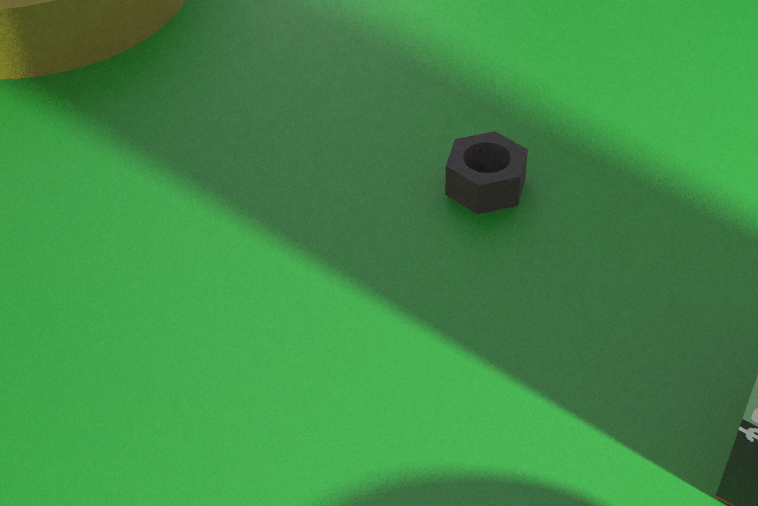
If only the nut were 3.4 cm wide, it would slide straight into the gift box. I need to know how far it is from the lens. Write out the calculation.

Actual span ~ 2.0 cm
Edges: (446, 169), (524, 176)
Span in the image = sqrt((524 - 446)**2 + (176 - 169)**2) = 78 px
Focal length ~ 1060 px
Depth = focal length * actual span / span in the image = 1060 * 2.0 / 78 = 27.2 cm
